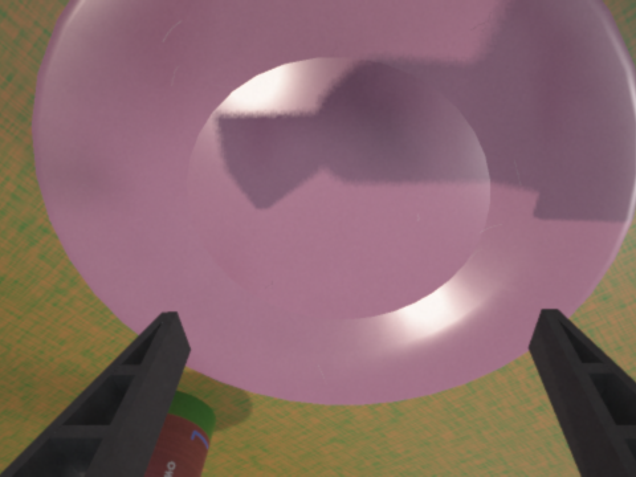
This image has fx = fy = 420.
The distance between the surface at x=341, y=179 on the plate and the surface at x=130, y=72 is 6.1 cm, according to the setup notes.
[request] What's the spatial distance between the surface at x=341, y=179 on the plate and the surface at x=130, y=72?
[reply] 6.1 cm
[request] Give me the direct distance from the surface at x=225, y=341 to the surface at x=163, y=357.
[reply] approx. 7.4 cm
